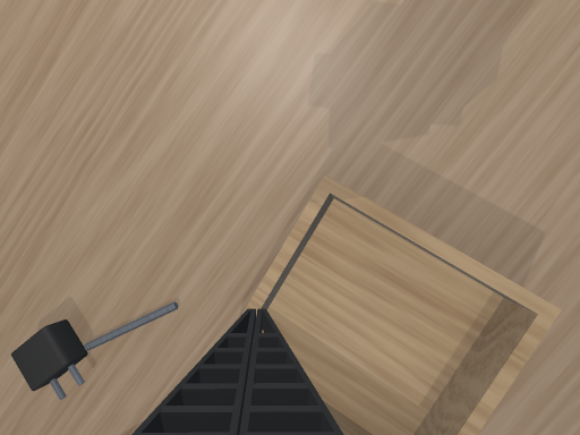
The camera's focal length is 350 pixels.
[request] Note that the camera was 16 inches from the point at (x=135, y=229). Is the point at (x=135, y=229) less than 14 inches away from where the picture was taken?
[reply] No.
